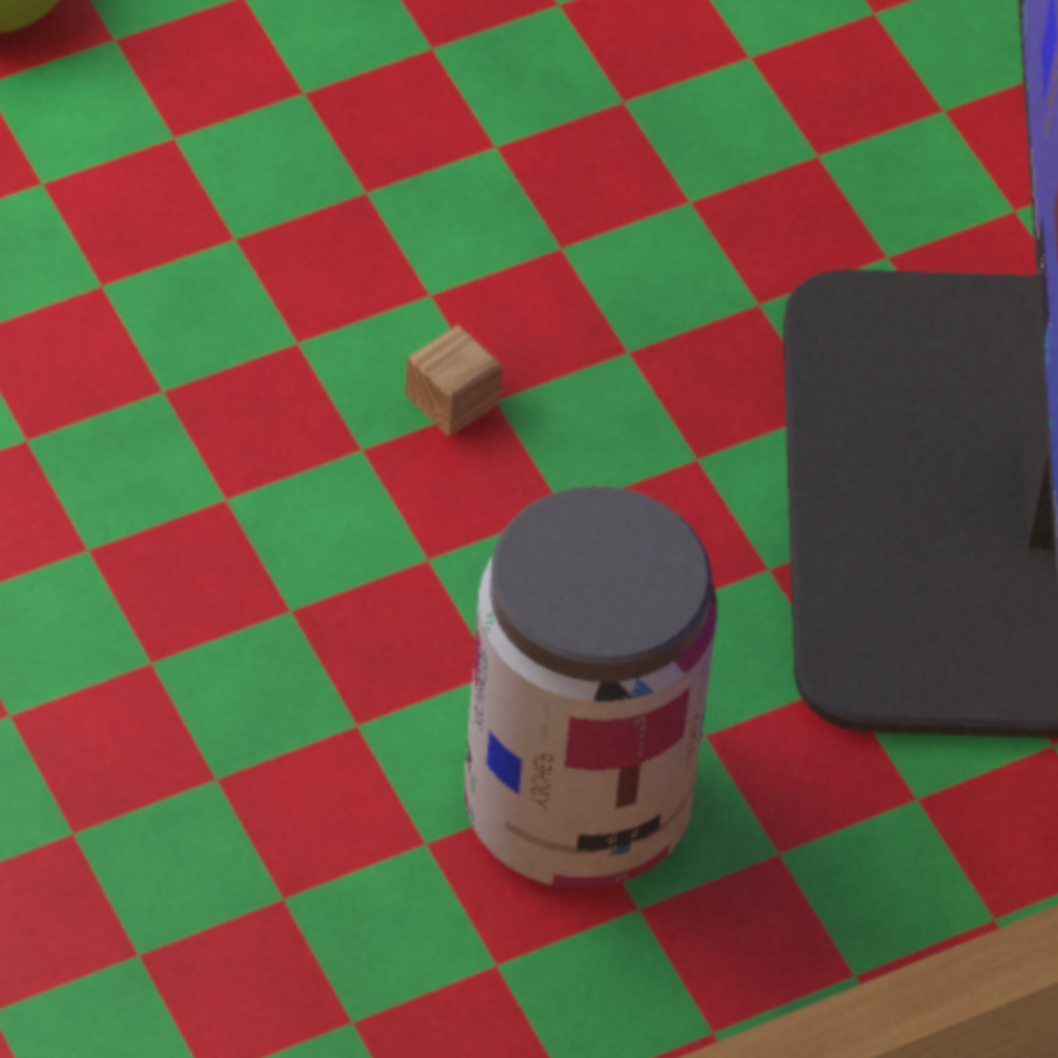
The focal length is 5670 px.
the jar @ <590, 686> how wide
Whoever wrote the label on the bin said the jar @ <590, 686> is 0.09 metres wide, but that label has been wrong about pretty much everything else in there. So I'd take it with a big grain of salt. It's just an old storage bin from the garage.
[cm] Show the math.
Depth ≈ 201.1 cm
Endpoints: (474, 676), (704, 697)
Size in the image = √((704 − 474)² + (697 − 676)²) = 231 px
Physical size = depth × size in the image ÷ focal length = 201.1 × 231 ÷ 5670 = 8.2 cm
